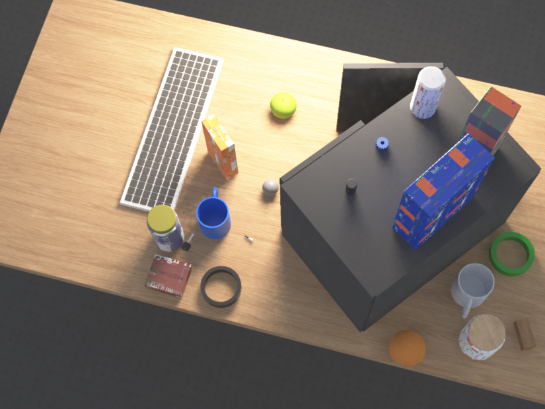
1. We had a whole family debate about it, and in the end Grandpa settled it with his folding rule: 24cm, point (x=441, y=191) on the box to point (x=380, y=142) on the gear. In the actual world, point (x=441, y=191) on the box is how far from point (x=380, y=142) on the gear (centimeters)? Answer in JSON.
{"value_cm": 24}
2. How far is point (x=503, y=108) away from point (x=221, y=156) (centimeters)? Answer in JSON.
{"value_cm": 58}
